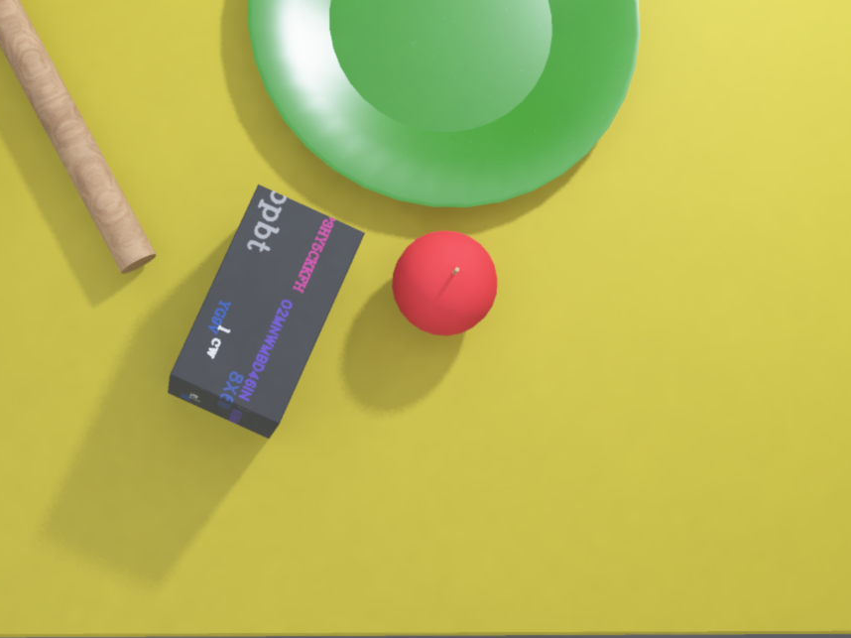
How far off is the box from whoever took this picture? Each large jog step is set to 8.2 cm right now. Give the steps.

Real size ~ 7.0 cm
Endpoints: (210, 287), (318, 336)
Size in the image = sqrt((318 - 210)**2 + (336 - 287)**2) = 119 px
Focal length ~ 1600 px
Depth = focal length * real size / size in the image = 1600 * 7.0 / 119 = 94.1 cm
